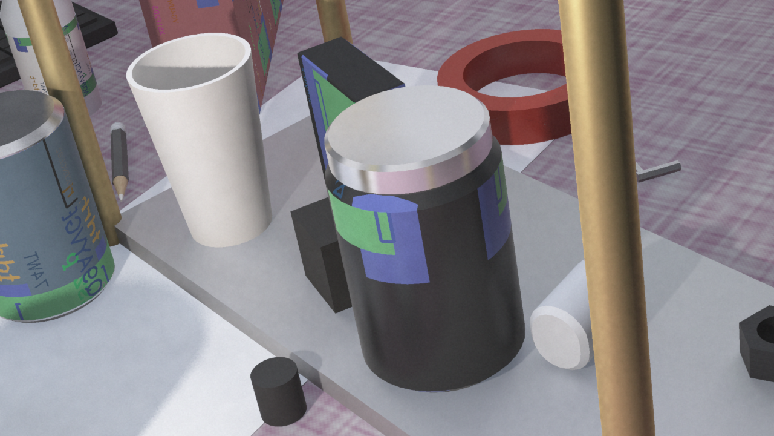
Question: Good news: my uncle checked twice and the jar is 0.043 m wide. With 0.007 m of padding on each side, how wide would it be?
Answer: 0.057 m

